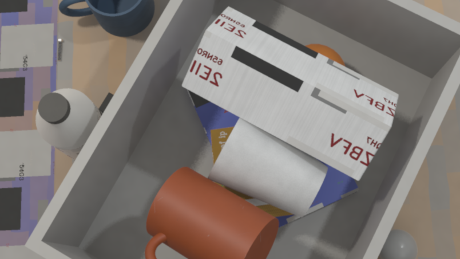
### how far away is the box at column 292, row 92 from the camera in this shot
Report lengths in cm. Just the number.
74.4

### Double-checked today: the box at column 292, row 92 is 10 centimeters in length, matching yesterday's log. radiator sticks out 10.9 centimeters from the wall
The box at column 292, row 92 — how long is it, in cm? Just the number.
10

